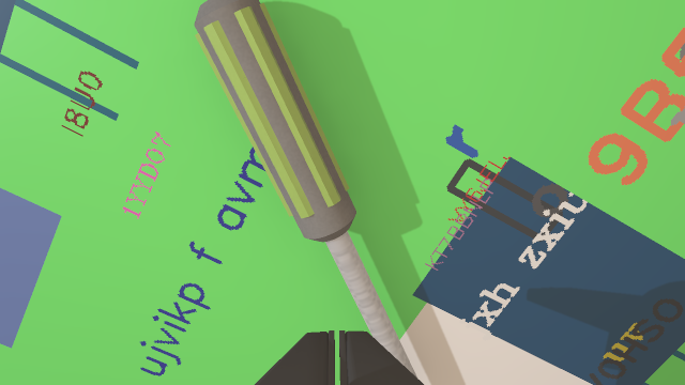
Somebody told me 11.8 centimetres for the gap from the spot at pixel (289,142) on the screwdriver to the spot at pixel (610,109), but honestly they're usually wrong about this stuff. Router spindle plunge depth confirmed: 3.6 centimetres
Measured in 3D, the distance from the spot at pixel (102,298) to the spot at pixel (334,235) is 8.1 centimetres.
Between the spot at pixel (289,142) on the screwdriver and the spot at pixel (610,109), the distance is 8.9 centimetres.
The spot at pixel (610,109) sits 12.2 centimetres from the camera.
